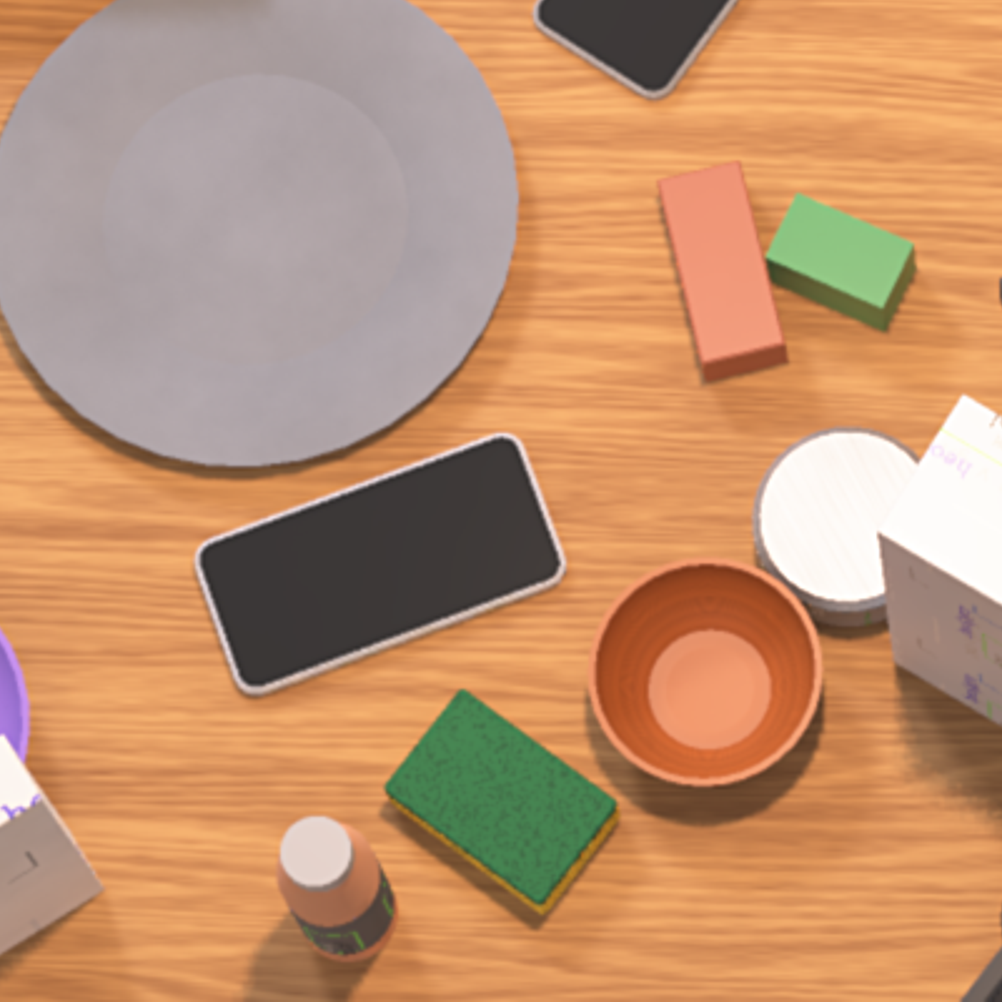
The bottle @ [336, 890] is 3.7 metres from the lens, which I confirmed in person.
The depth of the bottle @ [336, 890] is 3.7 metres.
